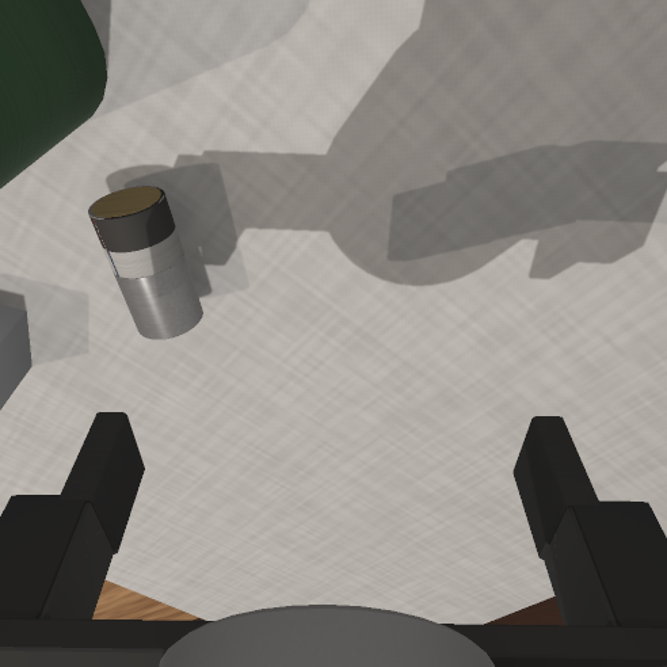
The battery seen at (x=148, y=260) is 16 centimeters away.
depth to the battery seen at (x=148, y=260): 16 centimeters
